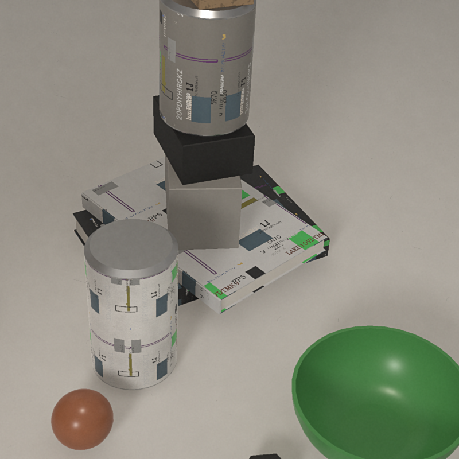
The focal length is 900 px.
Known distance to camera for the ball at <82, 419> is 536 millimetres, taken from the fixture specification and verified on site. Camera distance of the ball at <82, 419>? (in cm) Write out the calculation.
Distance: about 53.6 cm, as given
No estimate is needed, so the answer is 53.6 cm.
